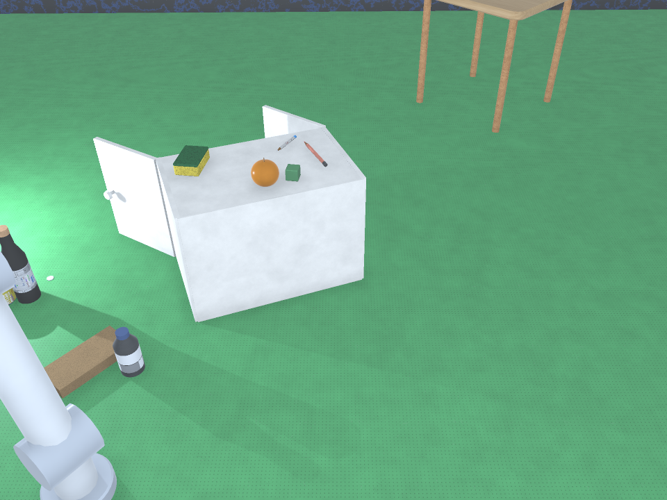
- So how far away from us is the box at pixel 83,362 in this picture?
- Approximately 1.49 metres
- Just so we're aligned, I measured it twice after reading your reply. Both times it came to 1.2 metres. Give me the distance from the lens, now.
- 1.2 metres
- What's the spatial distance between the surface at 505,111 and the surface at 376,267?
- Approximately 0.93 metres
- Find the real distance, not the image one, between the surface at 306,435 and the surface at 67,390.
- Approximately 0.46 metres
